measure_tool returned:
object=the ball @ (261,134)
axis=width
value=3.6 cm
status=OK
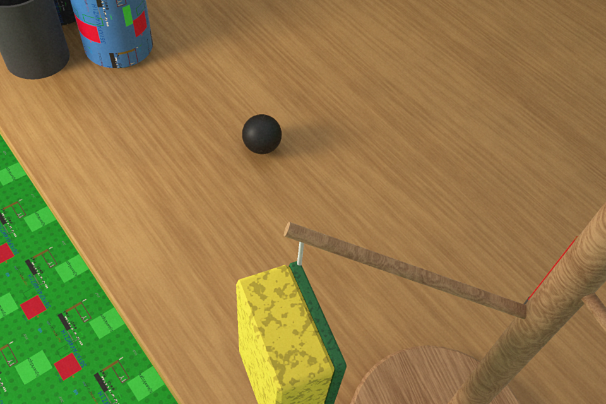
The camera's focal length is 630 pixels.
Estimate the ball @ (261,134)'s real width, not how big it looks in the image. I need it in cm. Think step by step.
Real size = 3.6 cm (your figure)
Answer: 3.6 cm
